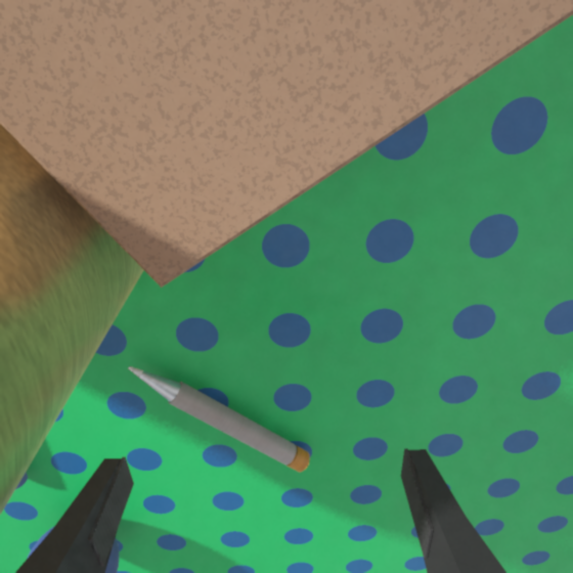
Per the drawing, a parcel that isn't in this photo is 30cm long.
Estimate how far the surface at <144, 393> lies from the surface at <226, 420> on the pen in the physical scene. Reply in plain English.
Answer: Straight-line distance, the surface at <226, 420> on the pen to the surface at <144, 393>: 3.7cm.
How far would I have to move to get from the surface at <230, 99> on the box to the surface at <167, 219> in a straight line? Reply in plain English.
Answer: A straight line from the surface at <230, 99> on the box to the surface at <167, 219> would be 2.3cm long.
